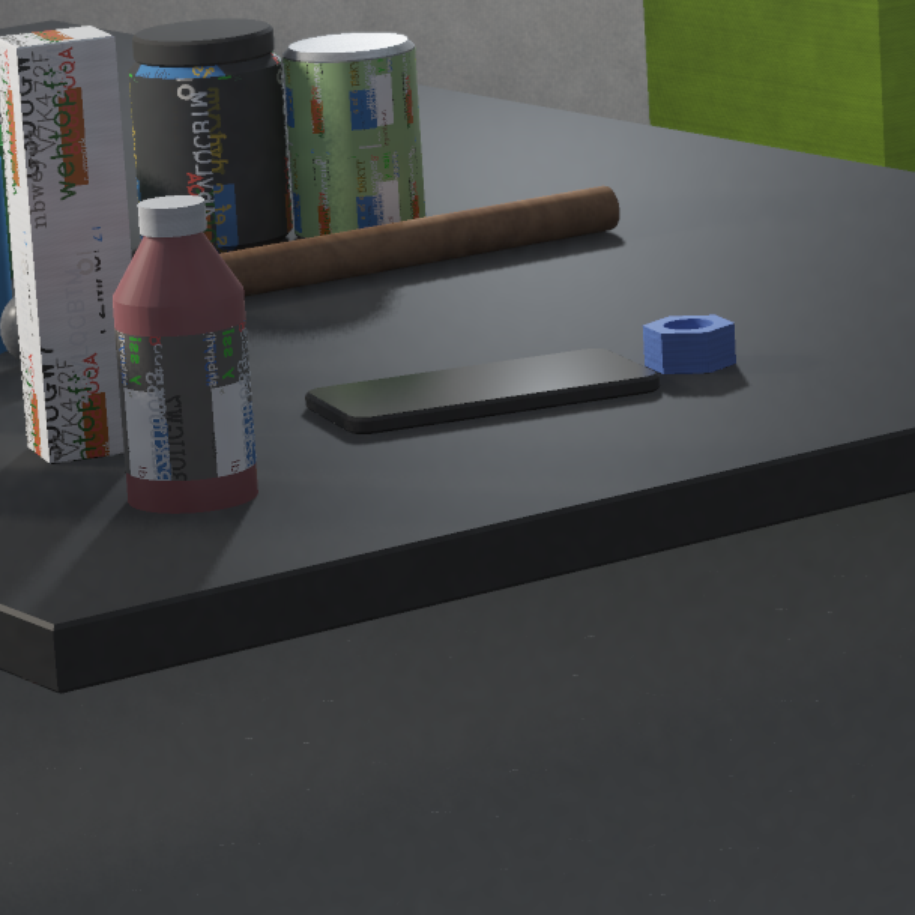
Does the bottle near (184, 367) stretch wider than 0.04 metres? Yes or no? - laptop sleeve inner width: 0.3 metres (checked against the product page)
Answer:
Yes.
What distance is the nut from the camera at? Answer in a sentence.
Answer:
Its depth is about 2.44 metres.
